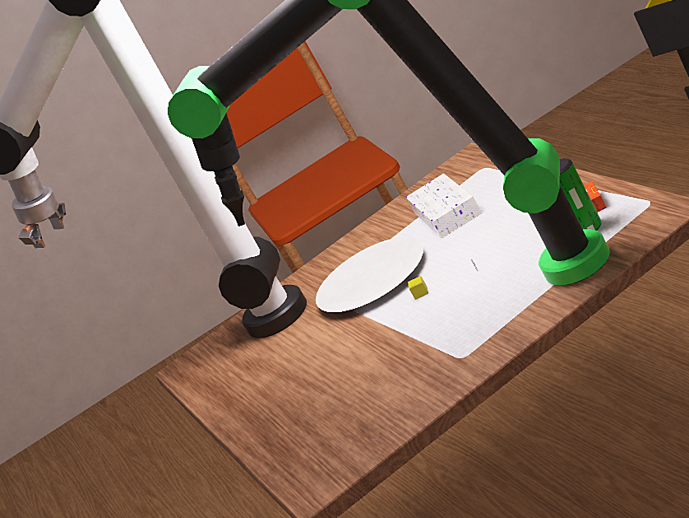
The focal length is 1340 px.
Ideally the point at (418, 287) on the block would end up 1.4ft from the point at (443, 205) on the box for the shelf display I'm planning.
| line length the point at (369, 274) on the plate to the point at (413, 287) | 0.7ft. |
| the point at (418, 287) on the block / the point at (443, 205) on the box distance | 0.8ft. |
